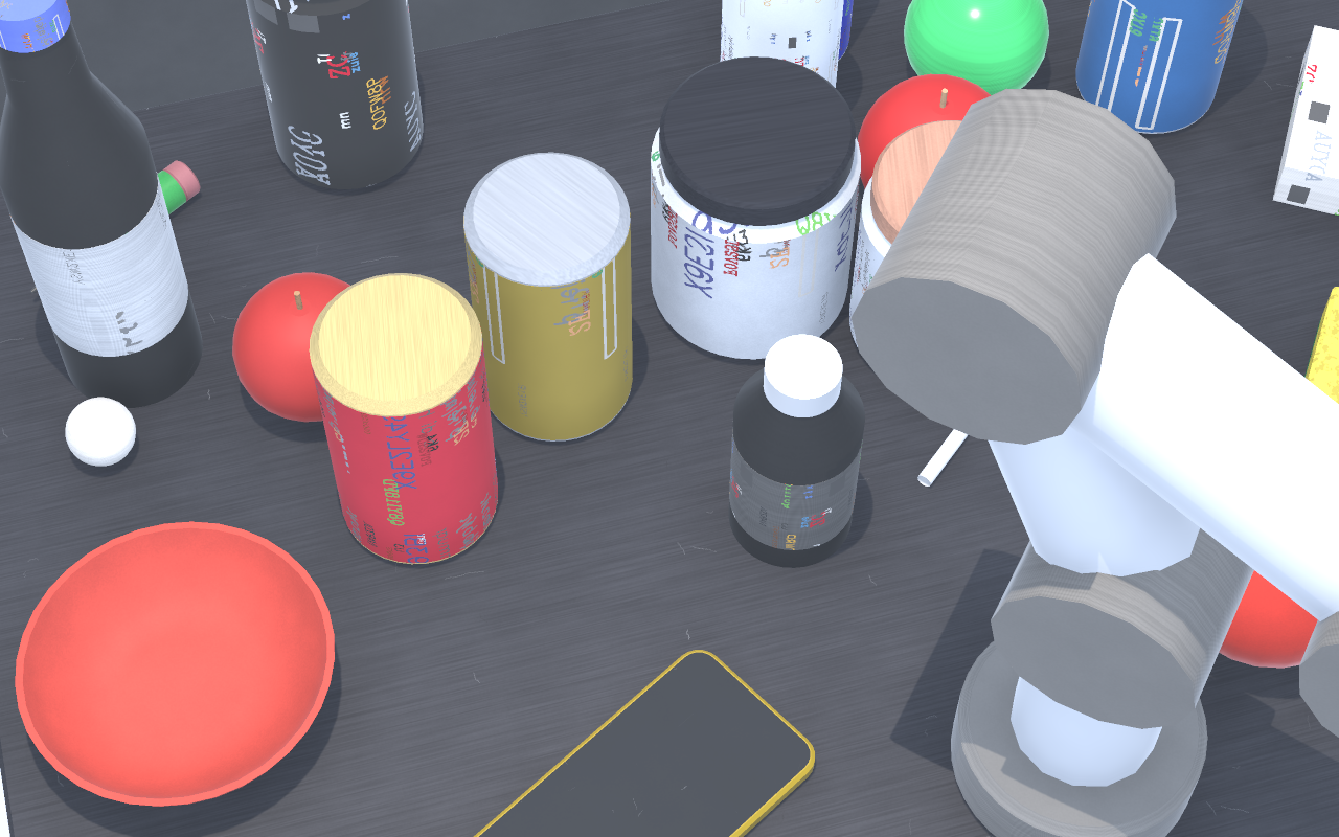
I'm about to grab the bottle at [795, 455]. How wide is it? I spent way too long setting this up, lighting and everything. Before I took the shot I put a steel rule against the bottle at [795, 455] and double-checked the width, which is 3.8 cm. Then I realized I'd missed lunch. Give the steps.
Physical span = 3.8 cm (from the question)
Answer: 3.8 cm
